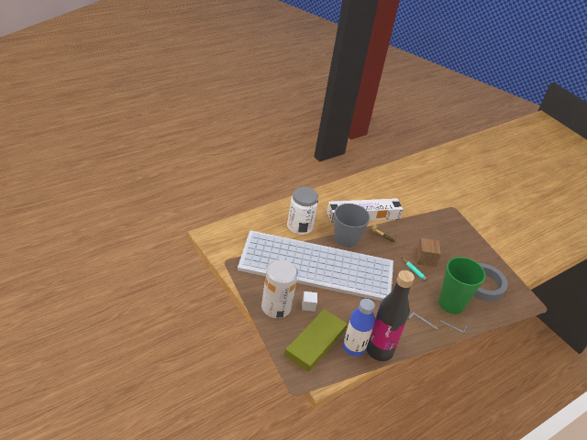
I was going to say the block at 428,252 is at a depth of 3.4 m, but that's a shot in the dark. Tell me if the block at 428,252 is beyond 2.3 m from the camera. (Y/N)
N
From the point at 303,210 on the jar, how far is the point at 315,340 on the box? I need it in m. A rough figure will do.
0.3 m
